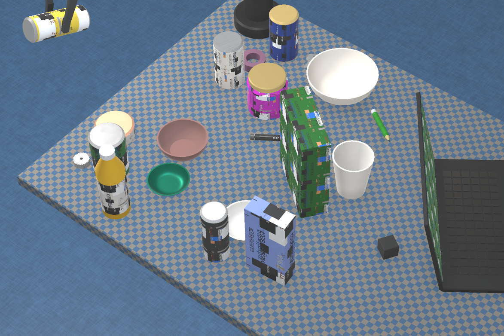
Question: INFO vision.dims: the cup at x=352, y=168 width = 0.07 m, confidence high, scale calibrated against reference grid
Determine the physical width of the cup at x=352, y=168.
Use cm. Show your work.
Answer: Actual size ≈ 7.0 cm (as stated)
There's nothing to calculate: the width is 7.0 cm.
